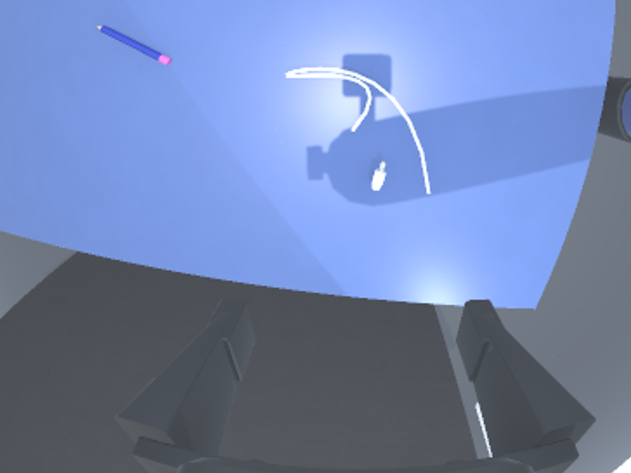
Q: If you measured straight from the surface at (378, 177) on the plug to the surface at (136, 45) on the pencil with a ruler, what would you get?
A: 33.3 centimeters
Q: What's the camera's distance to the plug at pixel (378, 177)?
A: 34 centimeters
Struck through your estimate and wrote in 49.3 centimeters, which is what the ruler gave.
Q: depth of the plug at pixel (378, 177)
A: 49.3 centimeters
